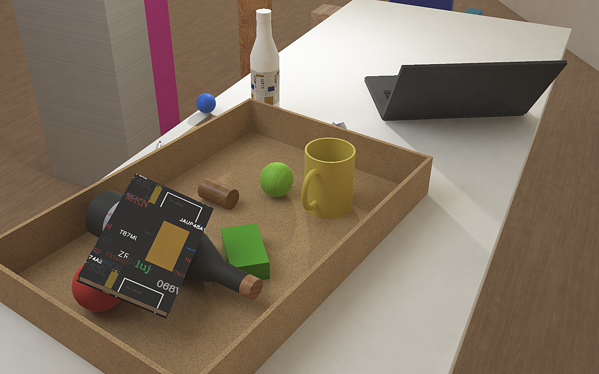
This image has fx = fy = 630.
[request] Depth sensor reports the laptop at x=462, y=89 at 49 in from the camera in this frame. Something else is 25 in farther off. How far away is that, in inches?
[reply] 74 in
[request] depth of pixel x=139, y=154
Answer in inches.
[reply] 47.7 in
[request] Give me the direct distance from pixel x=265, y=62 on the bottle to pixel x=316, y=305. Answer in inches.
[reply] 22.8 in
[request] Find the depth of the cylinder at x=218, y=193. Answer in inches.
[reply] 41 in
